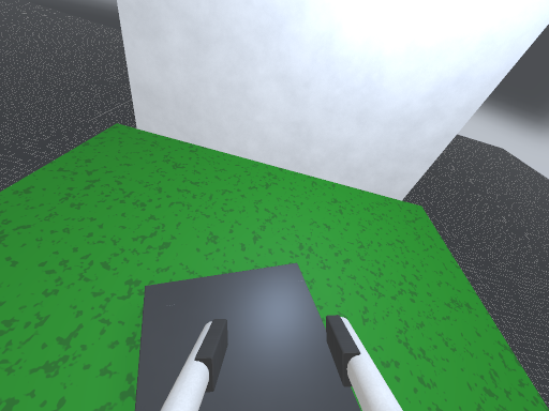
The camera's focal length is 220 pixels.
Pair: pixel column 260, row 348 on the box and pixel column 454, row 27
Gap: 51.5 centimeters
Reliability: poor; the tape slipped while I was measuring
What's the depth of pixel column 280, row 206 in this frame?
45.5 centimeters
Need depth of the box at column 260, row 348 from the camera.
22.3 centimeters
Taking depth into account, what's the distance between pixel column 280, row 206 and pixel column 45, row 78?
272.4 centimeters
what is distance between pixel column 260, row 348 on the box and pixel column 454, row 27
63.9 centimeters
